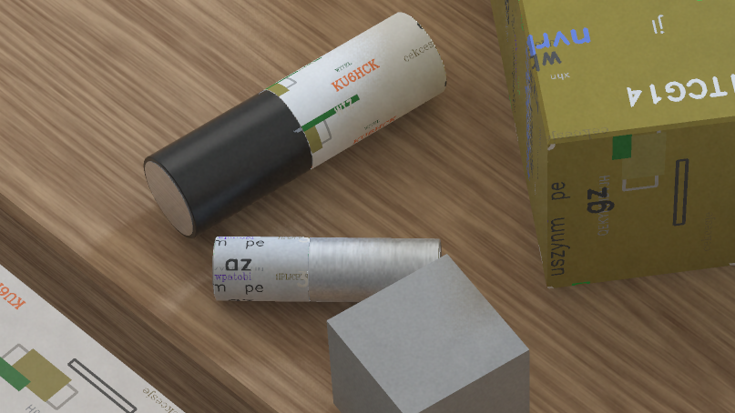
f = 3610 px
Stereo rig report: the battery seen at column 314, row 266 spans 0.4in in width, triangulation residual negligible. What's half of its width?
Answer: 0.2in
